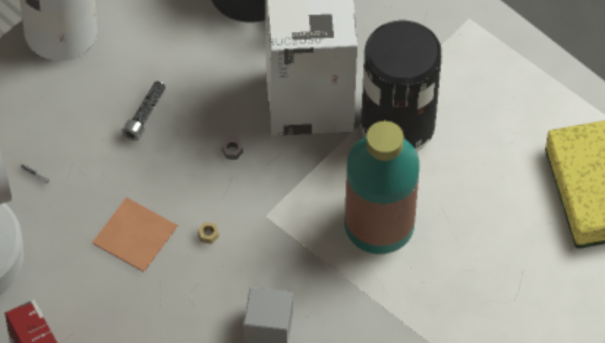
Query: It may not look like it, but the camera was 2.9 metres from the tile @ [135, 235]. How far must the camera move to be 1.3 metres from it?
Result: 1.6 metres
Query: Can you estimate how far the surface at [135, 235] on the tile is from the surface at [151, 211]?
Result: 0.03 metres
